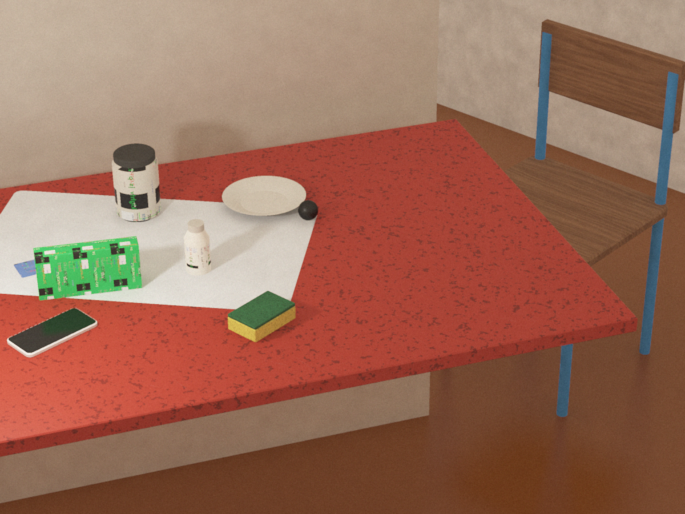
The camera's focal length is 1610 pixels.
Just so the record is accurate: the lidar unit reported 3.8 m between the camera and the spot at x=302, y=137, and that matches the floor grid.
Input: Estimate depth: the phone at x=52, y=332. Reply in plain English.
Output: The distance from the camera to the phone at x=52, y=332 is 2.94 m.
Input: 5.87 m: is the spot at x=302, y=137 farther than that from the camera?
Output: No
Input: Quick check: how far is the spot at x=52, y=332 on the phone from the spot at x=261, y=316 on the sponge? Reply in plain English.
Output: A string stretched from the spot at x=52, y=332 on the phone to the spot at x=261, y=316 on the sponge would measure 0.39 m.
